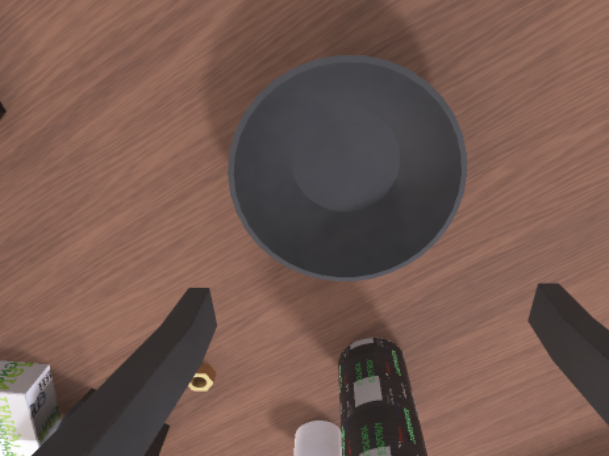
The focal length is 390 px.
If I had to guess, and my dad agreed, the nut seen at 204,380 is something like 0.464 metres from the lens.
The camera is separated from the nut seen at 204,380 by 0.325 metres.
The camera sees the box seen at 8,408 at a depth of 0.308 metres.
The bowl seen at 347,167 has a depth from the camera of 0.235 metres.
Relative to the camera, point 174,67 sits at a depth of 0.218 metres.
